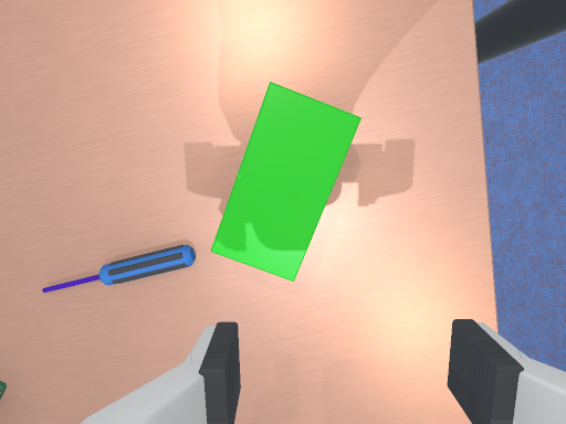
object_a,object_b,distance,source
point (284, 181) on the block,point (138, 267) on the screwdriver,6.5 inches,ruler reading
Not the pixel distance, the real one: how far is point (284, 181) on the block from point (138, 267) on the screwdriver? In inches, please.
Straight line: 6.5 inches.
